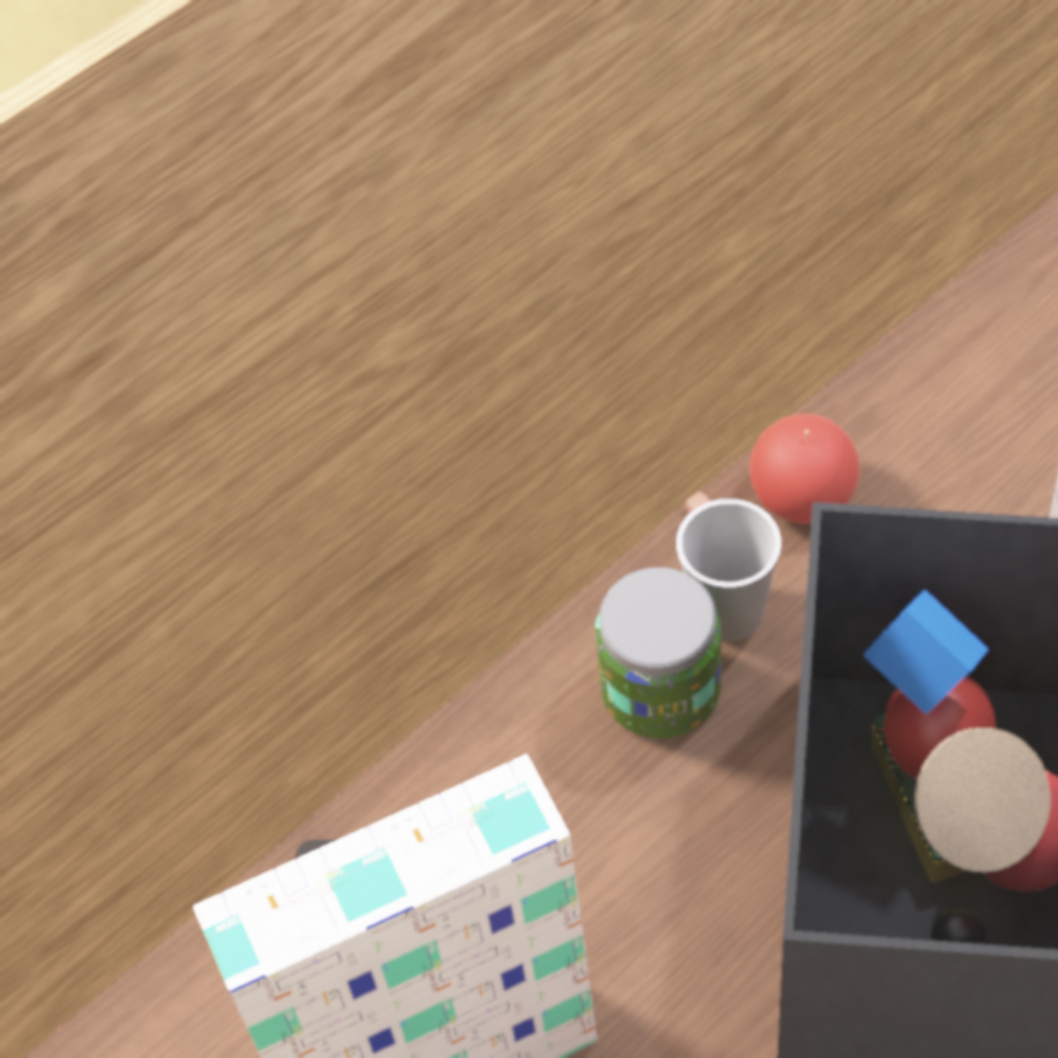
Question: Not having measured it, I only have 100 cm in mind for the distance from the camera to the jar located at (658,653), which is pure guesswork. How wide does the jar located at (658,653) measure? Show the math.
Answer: Depth ≈ 157.1 cm
Edge pixels: (598, 653), (720, 653)
Span in the image = 720 - 598 = 122 px
Focal length ≈ 2310 px
Physical span = depth * span in the image / focal length = 157.1 * 122 / 2310 = 8.3 cm
